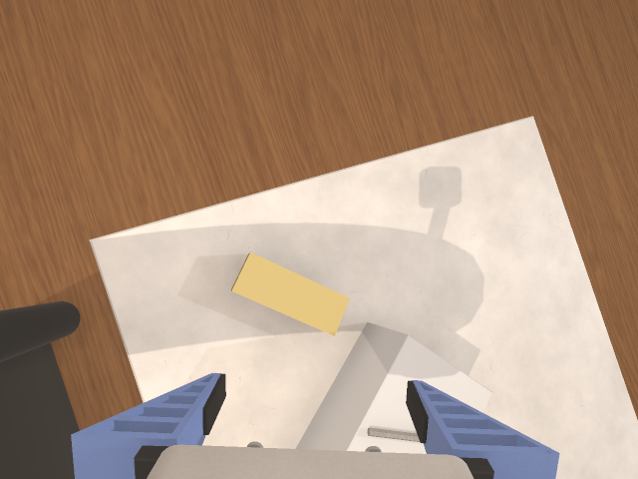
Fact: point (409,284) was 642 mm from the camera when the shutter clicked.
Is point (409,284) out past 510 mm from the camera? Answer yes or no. Yes.
